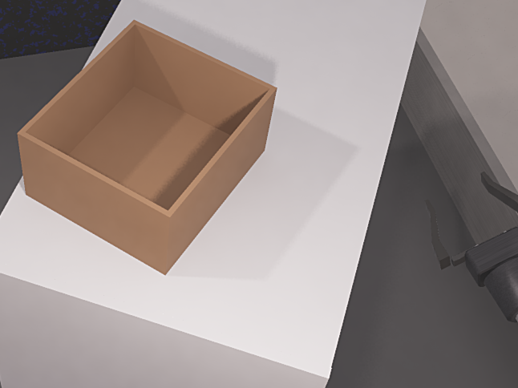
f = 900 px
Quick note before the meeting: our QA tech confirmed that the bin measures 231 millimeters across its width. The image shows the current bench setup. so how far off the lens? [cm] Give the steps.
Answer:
Real size ≈ 23.1 cm (given)
Edges: (62, 89), (233, 188)
Size in pixels = √((233 - 62)² + (188 - 89)²) = 198 px
Depth = focal length · real size / size in pixels = 900 · 23.1 / 198 = 105.0 cm
